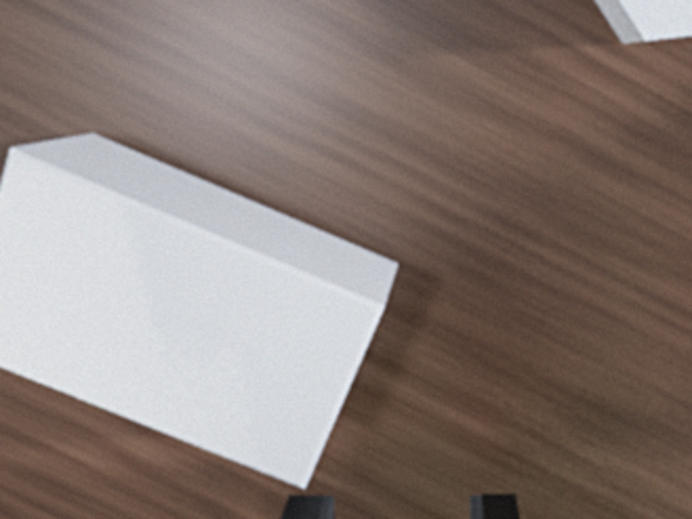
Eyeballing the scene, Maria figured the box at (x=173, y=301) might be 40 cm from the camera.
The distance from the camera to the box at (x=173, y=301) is 12.4 cm.
